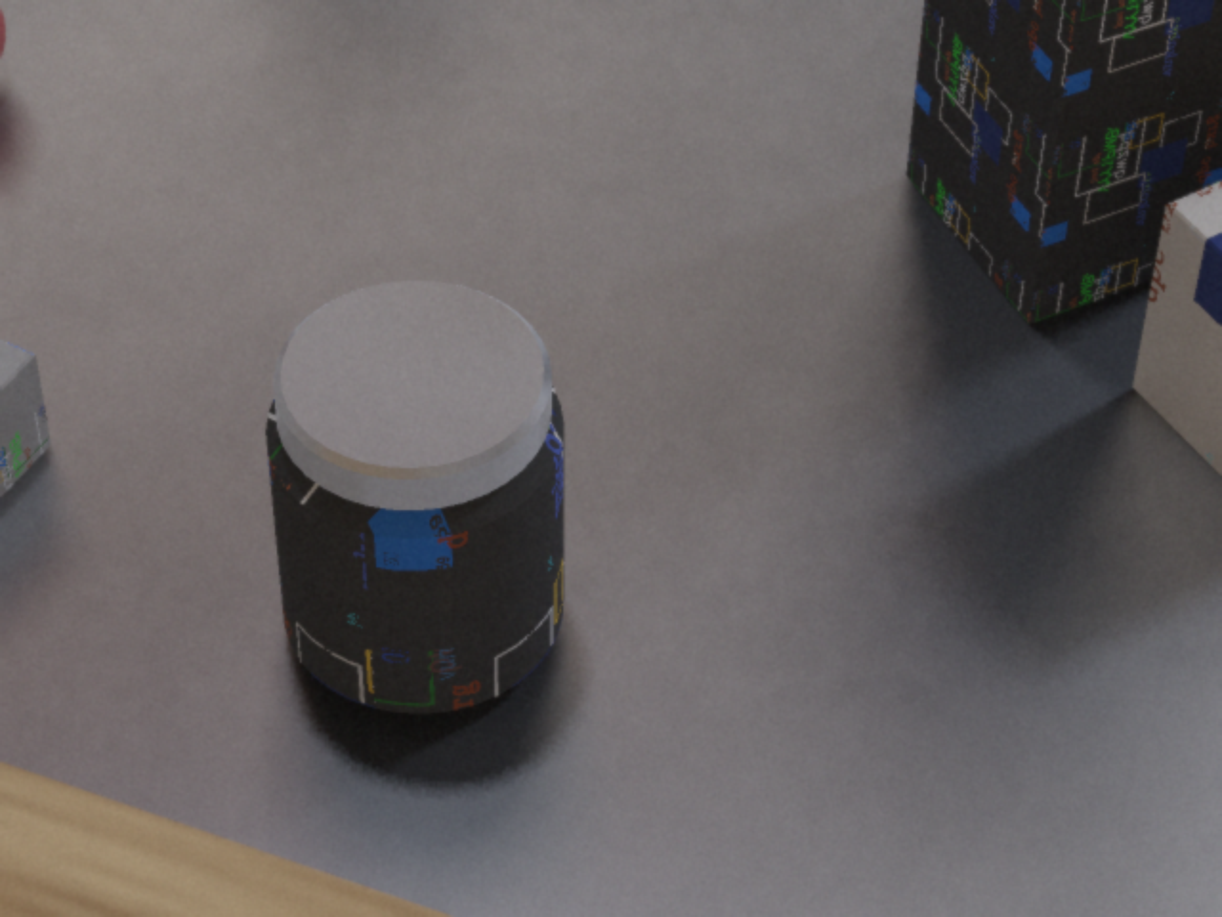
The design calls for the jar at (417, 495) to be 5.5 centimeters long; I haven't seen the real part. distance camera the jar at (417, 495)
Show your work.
Physical span ~ 11.2 cm
Endpoints: (414, 281), (414, 711)
Span in the image = 711 - 281 = 430 px
Focal length ~ 3230 px
Distance = focal length * physical span / span in the image = 3230 * 11.2 / 430 = 84.1 cm
